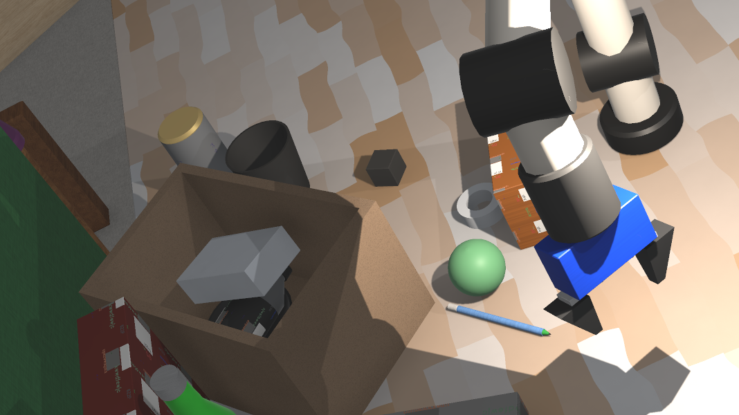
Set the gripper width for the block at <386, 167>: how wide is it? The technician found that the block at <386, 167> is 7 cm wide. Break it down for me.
Real span ≈ 7.0 cm (as stated)
There's nothing to calculate: the width is 7.0 cm.
